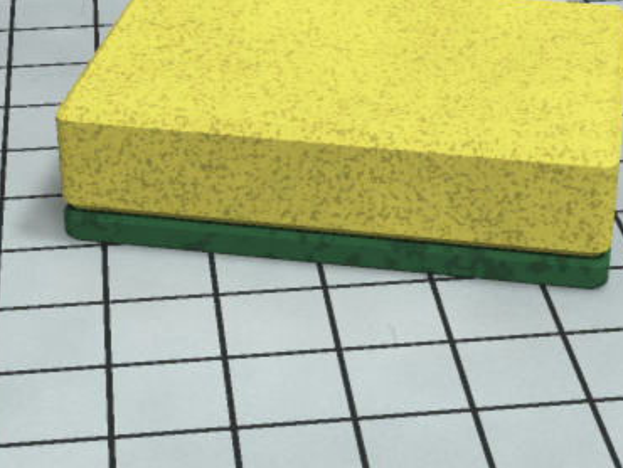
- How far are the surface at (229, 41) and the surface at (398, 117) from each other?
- roughly 4.2 cm
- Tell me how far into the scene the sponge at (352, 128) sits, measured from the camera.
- roughly 30 cm
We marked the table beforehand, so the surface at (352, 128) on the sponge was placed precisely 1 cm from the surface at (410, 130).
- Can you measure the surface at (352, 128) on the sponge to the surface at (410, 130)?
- 1 cm
